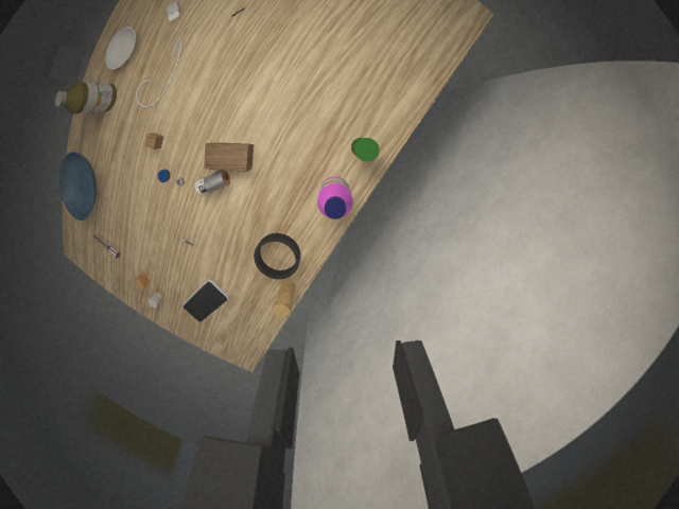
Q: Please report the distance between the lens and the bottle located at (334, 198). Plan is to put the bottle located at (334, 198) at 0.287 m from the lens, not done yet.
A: 0.333 m
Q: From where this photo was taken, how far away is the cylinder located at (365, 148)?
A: 0.333 m
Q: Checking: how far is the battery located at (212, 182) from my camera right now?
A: 0.395 m
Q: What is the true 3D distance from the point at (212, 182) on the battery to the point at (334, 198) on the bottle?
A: 0.233 m
